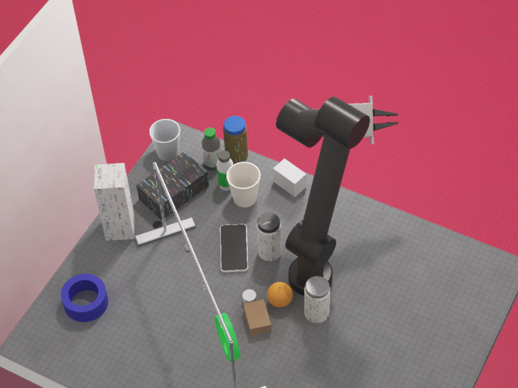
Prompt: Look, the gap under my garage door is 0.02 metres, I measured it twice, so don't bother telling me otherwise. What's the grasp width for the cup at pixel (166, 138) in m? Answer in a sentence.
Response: The true width of the cup at pixel (166, 138) is 0.07 metres.

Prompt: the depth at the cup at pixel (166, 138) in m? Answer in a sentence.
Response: The z-distance from the camera to the cup at pixel (166, 138) is 3.33 metres.

